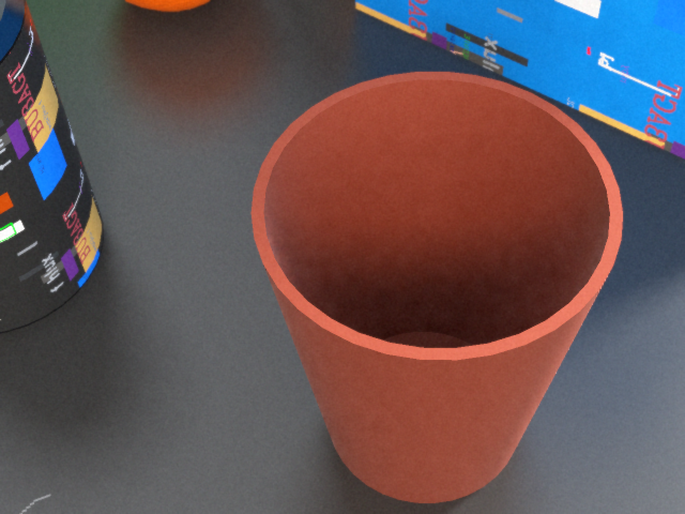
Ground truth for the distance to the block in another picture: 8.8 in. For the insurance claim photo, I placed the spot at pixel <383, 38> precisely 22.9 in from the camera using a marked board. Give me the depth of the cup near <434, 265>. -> The camera is 17 in from the cup near <434, 265>.
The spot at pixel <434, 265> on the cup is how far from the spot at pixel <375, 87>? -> 3.7 in
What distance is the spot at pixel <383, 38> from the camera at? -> 22.9 in from the camera.
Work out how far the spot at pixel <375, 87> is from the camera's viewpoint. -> Depth: 14.3 in.
